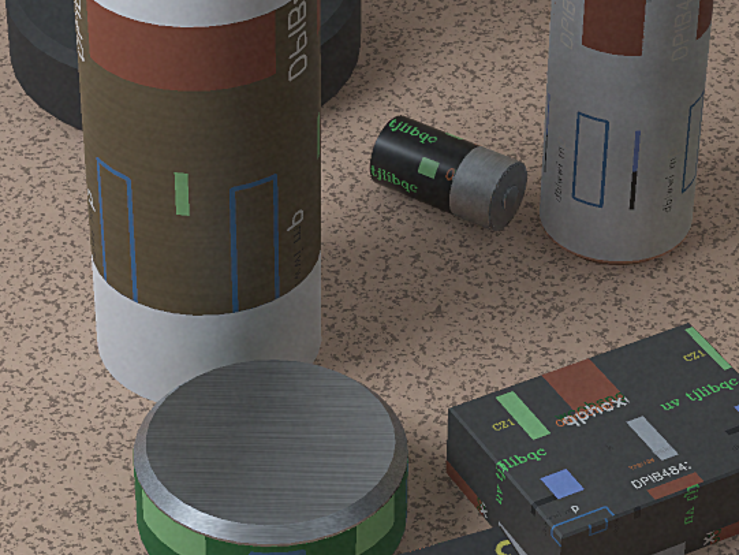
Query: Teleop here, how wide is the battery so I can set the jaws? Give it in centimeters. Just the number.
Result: 2.6
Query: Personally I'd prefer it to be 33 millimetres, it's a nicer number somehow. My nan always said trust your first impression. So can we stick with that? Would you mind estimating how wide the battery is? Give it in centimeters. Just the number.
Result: 2.6
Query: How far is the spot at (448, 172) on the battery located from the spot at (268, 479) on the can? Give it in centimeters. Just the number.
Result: 18.4
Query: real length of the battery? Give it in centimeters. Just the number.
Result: 5.5
